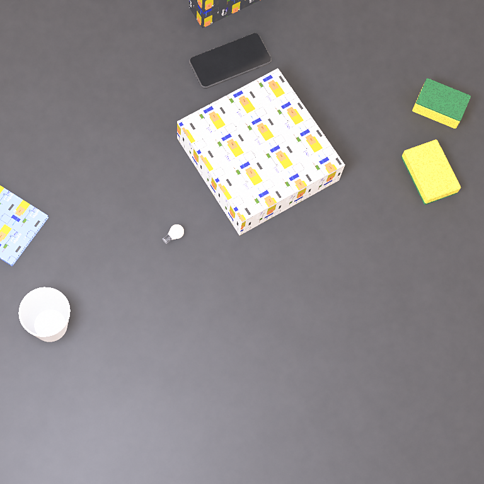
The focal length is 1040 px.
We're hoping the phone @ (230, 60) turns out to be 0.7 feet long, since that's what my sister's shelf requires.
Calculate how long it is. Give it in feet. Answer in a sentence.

Along its longest axis, the phone @ (230, 60) measures 0.5 feet.

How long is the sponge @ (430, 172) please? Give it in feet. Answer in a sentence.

Along its longest axis, the sponge @ (430, 172) measures 0.4 feet.

